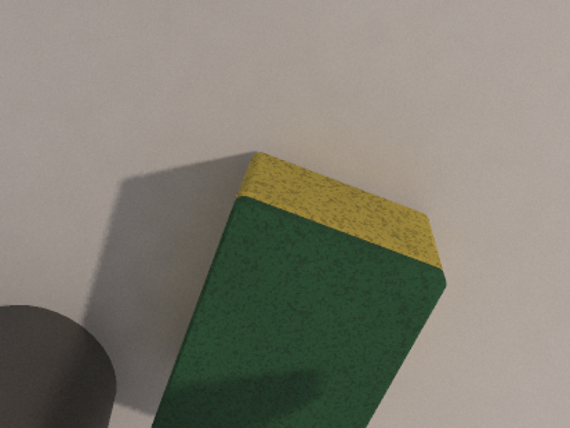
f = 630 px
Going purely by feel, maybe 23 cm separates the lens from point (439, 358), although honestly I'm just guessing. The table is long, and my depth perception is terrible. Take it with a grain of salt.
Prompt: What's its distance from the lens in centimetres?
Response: About 21.7 cm

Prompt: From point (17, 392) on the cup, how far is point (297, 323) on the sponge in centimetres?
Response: About 8.3 cm

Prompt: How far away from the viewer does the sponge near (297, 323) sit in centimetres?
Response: About 16.8 cm

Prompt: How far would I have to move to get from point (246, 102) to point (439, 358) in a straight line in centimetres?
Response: About 10.9 cm

